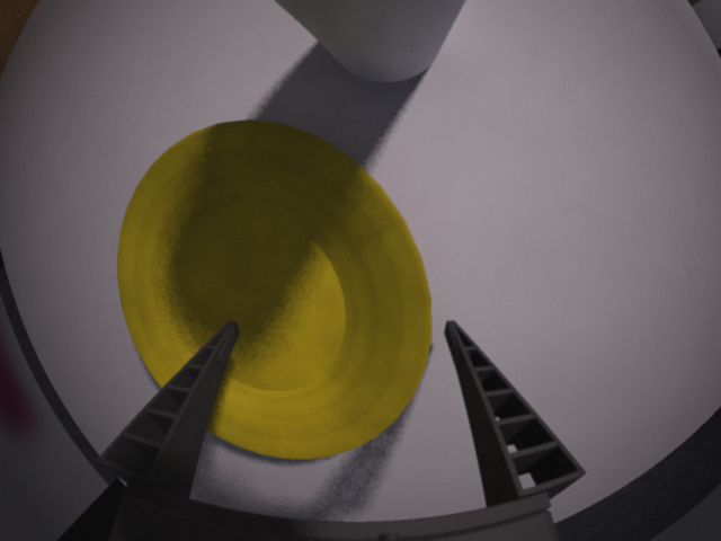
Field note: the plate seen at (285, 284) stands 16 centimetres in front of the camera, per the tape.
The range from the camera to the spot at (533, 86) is 12 centimetres.
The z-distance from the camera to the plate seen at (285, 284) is 16 centimetres.
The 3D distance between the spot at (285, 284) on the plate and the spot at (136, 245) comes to 11 centimetres.
